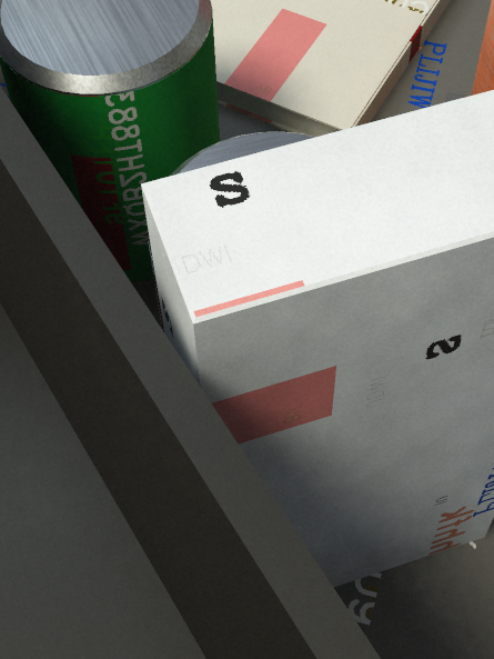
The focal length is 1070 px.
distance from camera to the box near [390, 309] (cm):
22.4
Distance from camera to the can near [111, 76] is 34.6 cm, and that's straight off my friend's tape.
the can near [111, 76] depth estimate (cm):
34.6
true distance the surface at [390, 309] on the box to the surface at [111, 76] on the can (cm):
16
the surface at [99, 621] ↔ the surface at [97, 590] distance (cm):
1.1
